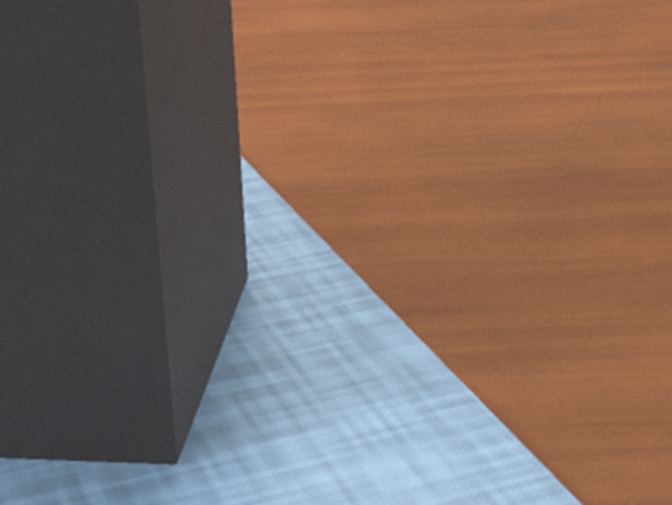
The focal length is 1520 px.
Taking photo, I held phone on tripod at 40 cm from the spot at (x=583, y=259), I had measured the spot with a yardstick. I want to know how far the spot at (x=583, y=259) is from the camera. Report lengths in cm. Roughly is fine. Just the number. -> 40
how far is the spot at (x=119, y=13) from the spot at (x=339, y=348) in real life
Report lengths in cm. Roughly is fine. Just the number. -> 11
